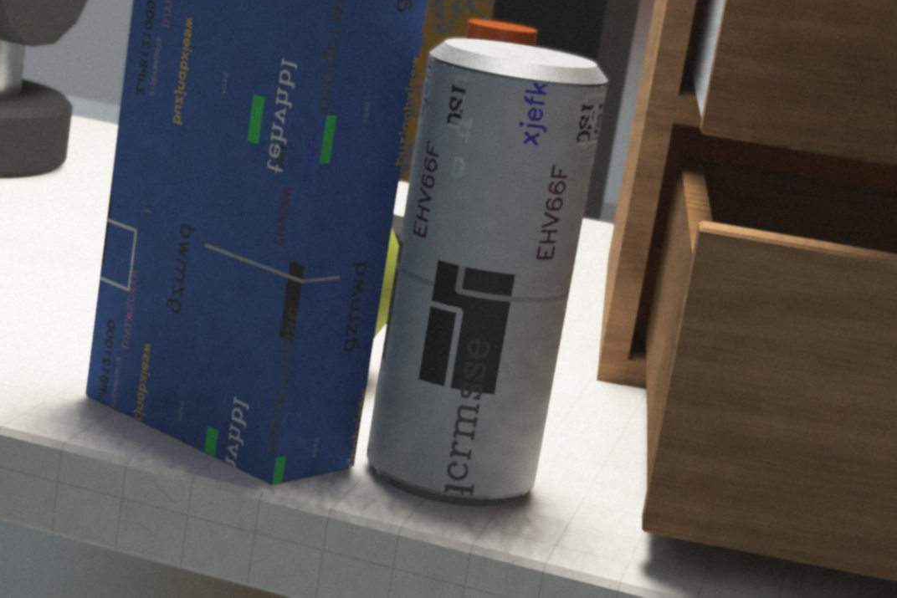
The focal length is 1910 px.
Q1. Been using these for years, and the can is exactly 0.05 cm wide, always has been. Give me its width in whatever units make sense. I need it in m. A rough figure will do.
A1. 0.05 cm can't be right. It looks like about 0.05 meters.

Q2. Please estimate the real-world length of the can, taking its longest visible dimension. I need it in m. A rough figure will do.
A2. about 0.14 meters

